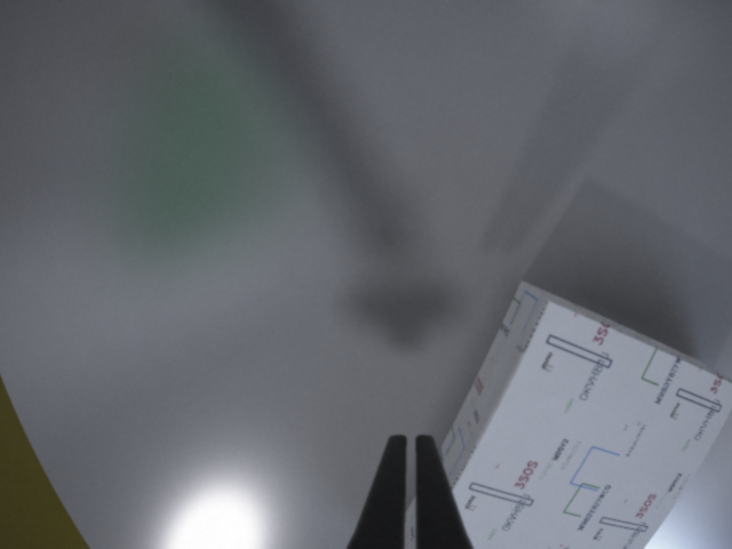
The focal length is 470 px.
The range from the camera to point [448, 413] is 7.7 in.
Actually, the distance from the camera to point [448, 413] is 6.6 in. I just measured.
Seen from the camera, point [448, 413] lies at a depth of 6.6 in.
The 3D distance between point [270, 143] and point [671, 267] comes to 6.2 in.
